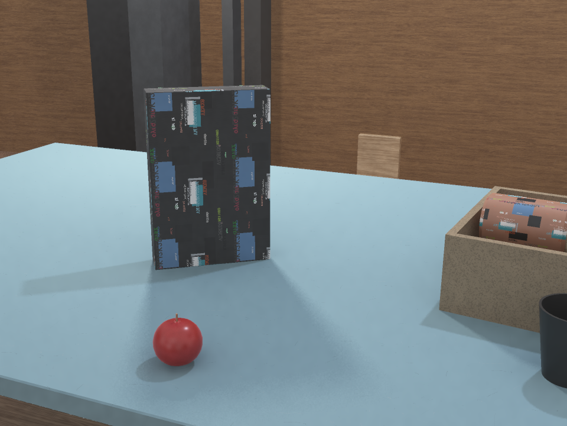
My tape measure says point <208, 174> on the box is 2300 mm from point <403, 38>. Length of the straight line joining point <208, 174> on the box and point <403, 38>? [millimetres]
2300
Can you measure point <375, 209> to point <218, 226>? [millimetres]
357
